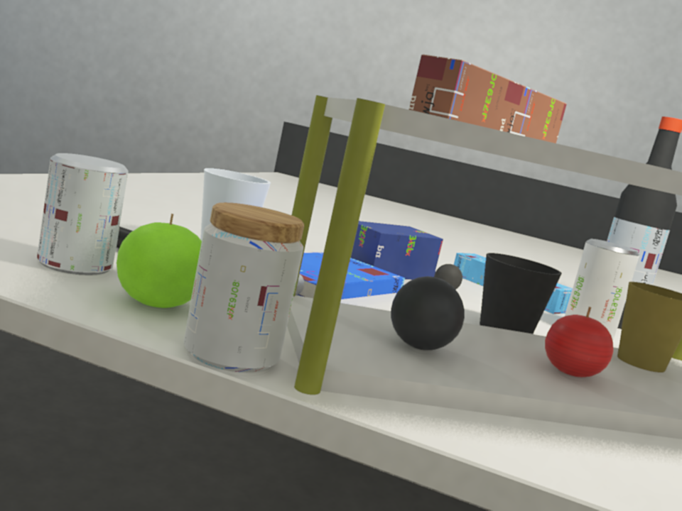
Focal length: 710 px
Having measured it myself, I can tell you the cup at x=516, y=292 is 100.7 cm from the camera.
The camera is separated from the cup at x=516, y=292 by 100.7 cm.
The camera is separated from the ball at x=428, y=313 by 76.2 cm.
